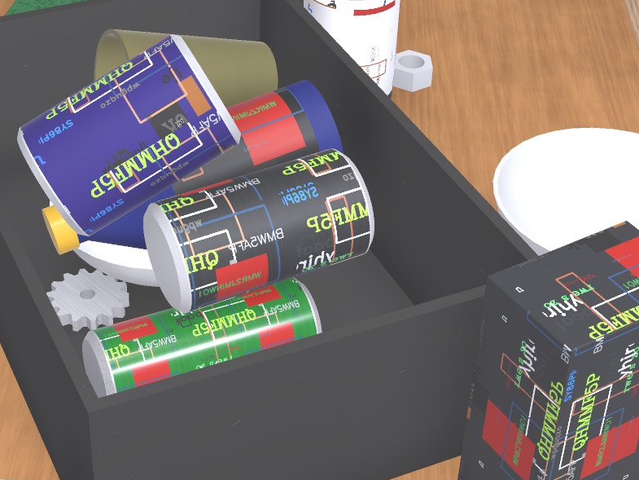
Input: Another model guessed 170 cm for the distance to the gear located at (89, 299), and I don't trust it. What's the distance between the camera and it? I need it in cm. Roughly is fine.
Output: 88
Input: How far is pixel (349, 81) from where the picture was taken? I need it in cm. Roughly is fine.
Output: 91
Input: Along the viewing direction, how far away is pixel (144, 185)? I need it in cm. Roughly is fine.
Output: 79
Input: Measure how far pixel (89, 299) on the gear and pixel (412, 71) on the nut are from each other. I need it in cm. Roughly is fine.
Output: 36
